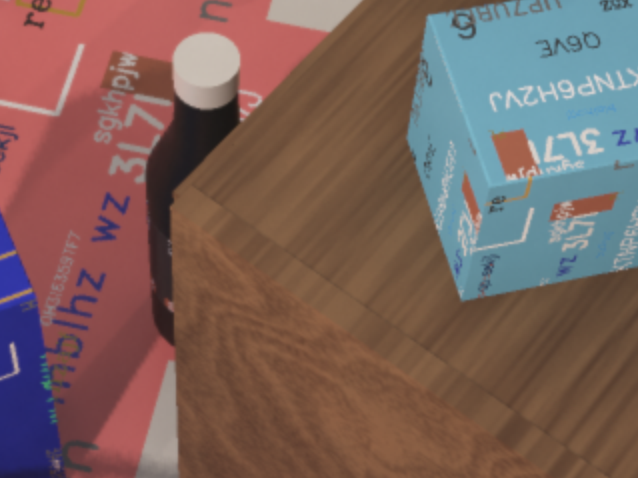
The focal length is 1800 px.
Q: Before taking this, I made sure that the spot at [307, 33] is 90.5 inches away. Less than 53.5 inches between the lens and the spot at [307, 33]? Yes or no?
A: No
